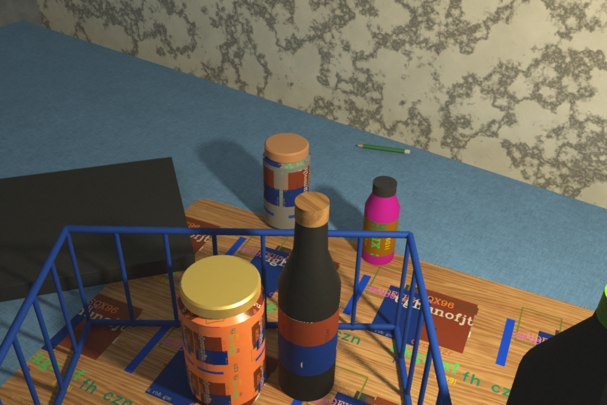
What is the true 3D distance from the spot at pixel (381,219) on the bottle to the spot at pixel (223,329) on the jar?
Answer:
288 mm
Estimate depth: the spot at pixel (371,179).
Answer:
994 mm
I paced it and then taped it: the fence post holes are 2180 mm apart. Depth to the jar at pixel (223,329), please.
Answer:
567 mm
